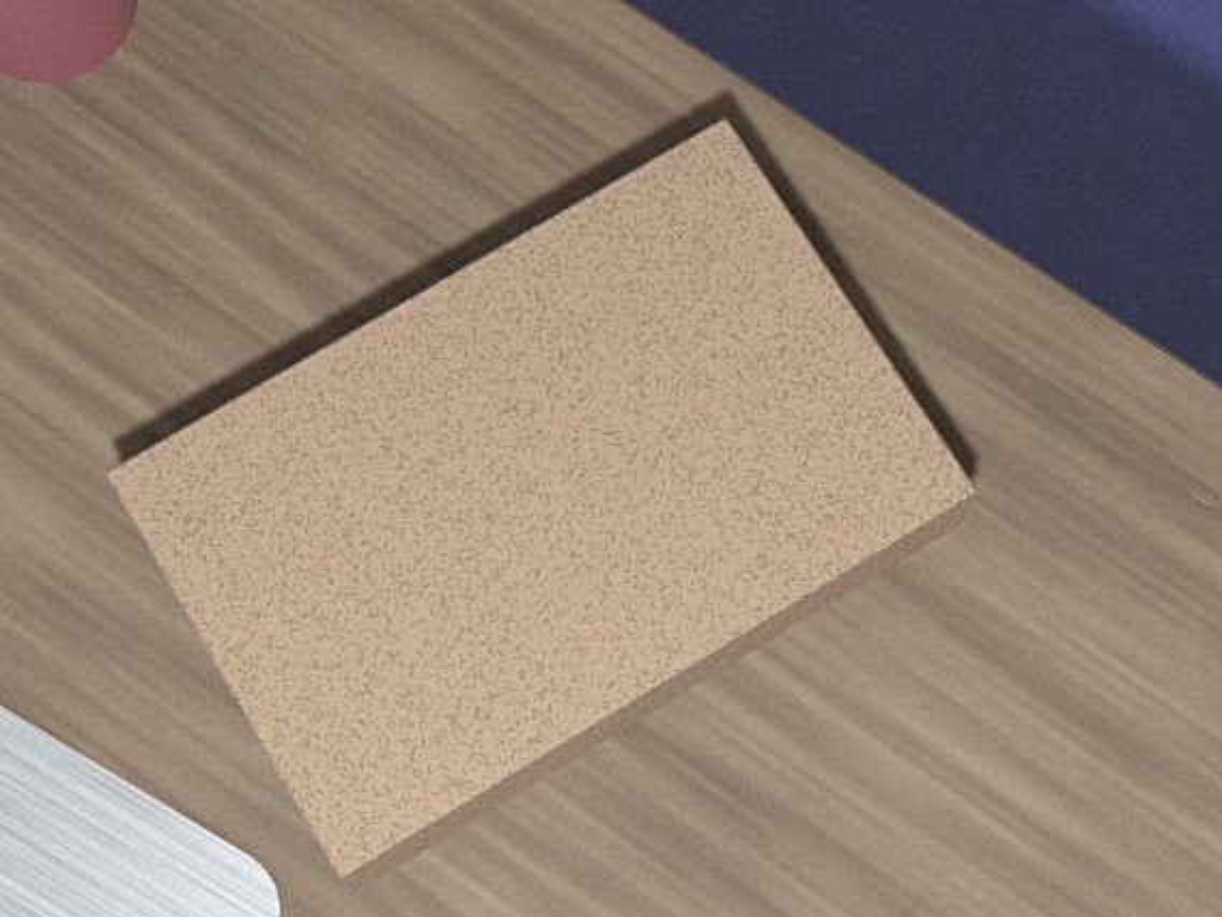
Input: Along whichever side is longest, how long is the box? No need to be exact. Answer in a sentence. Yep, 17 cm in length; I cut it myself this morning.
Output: The stated value is 17 cm.
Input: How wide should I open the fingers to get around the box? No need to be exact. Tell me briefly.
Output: 11 cm wide.
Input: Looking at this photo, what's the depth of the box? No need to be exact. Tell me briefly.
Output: Depth: 57 cm.
